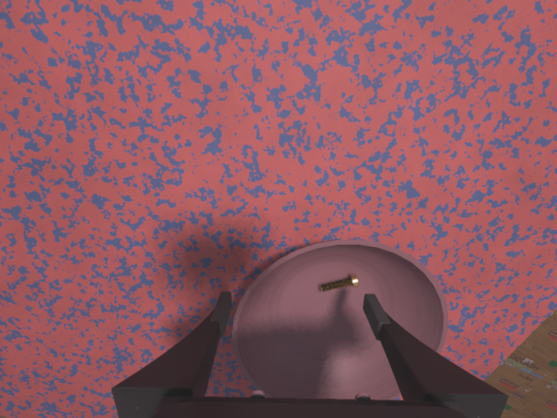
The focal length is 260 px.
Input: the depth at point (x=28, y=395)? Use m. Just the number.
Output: 0.22
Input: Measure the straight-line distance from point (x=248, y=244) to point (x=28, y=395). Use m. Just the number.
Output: 0.24
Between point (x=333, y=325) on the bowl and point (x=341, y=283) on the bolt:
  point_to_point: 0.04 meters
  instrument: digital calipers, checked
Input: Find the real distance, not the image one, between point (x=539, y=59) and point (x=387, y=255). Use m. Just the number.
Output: 0.14
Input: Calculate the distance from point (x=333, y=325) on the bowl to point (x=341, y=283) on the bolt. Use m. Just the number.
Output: 0.04
